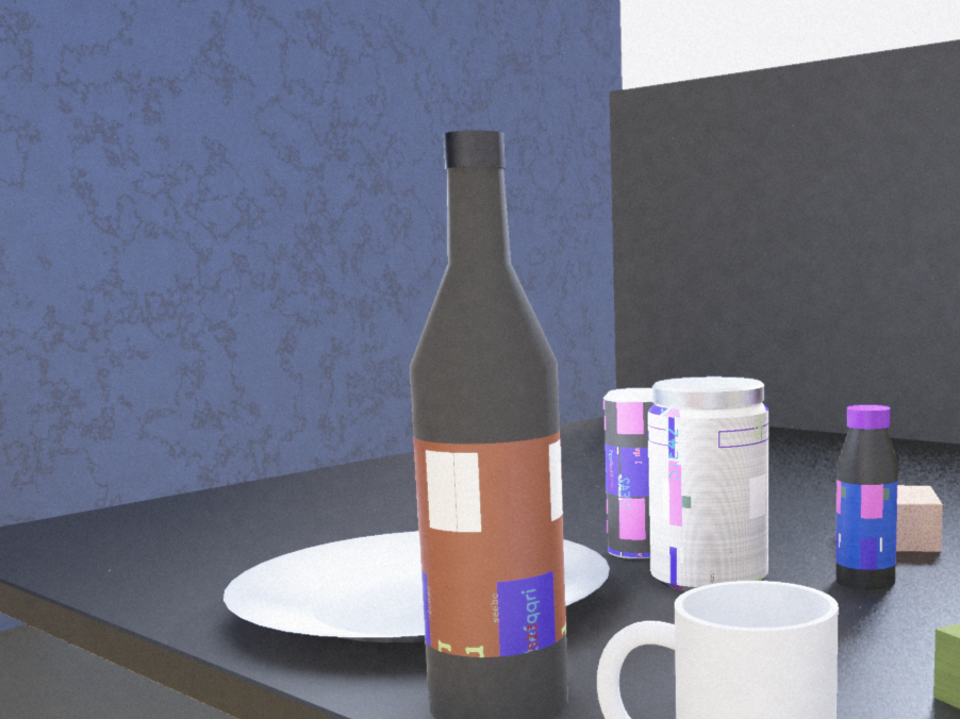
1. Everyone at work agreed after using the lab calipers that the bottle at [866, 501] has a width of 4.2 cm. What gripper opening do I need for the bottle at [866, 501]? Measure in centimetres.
4.2
